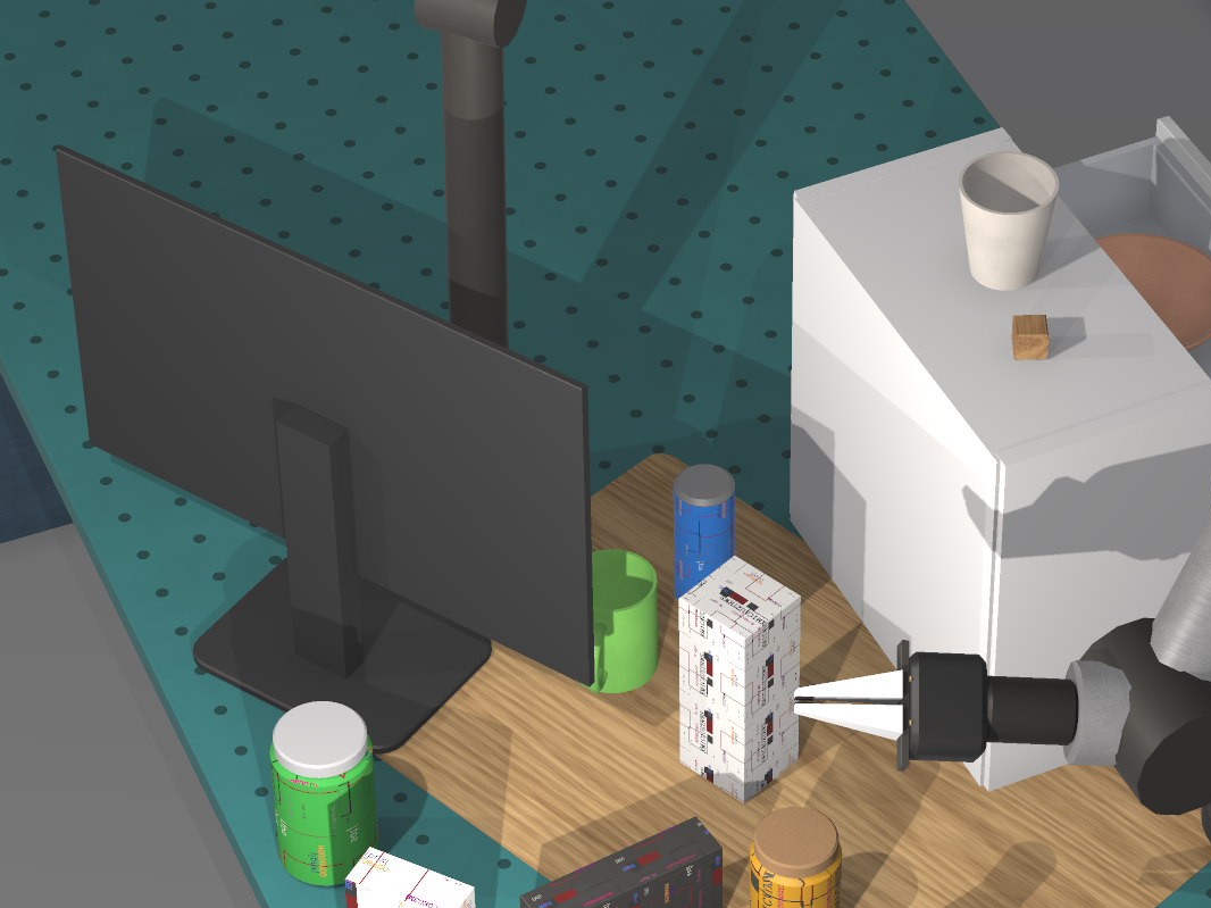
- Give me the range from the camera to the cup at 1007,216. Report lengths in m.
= 3.99
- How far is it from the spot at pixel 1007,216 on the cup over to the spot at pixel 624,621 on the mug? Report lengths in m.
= 0.5
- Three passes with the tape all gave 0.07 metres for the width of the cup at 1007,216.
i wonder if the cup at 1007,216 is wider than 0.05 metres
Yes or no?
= Yes.
